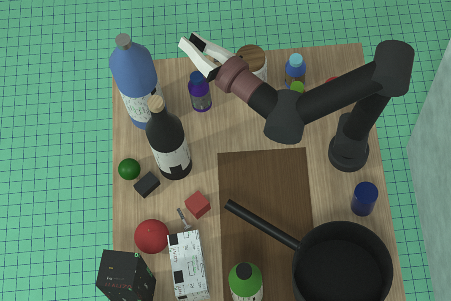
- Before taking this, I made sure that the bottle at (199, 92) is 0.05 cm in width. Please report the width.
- 0.05 cm can't be right. It looks like about 0.05m.
